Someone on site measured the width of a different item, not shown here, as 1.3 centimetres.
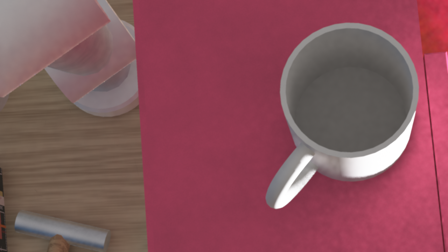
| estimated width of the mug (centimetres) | 6.9 |
